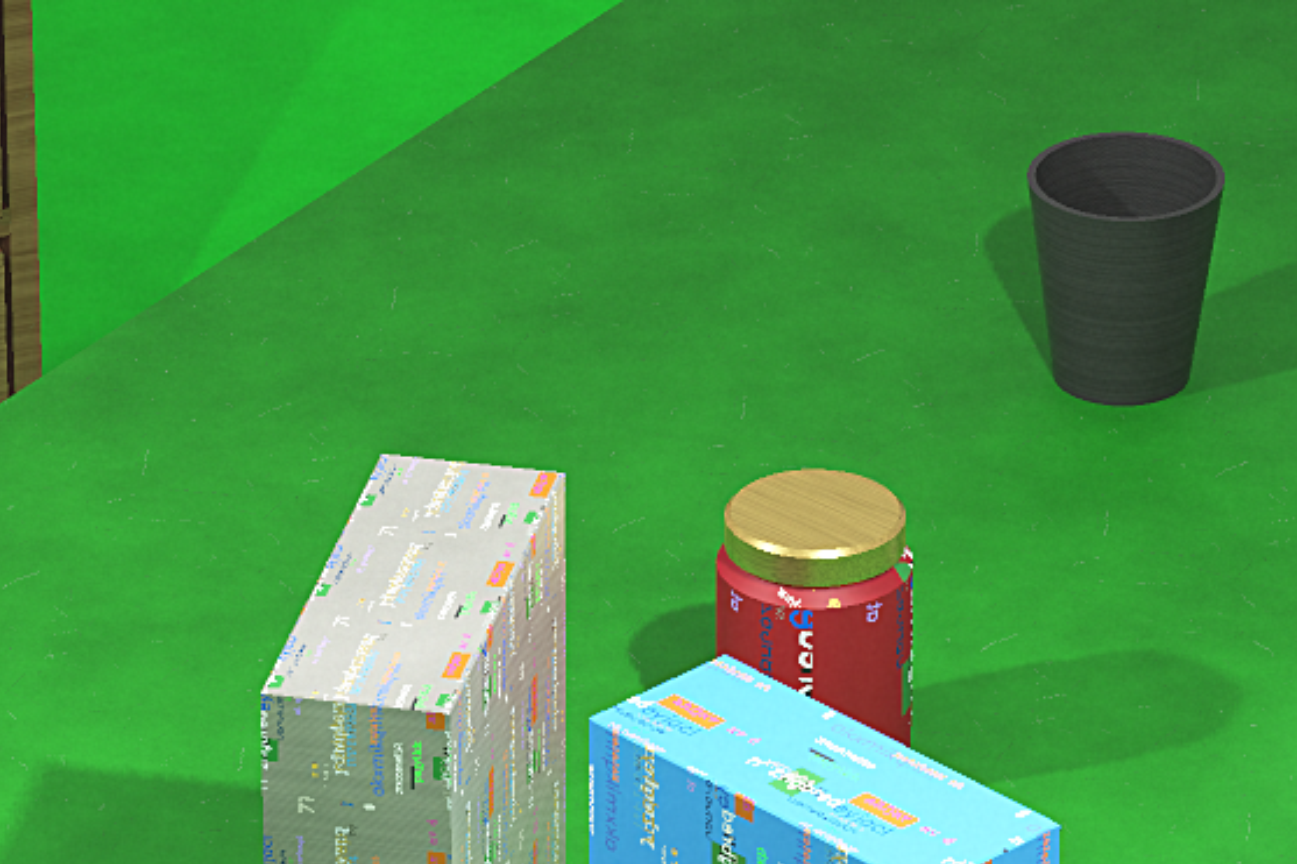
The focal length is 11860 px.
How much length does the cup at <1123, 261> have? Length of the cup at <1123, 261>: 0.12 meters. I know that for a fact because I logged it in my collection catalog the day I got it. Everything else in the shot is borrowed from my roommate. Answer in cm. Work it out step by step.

True size: about 12.0 cm, as given
Answer: 12.0 cm
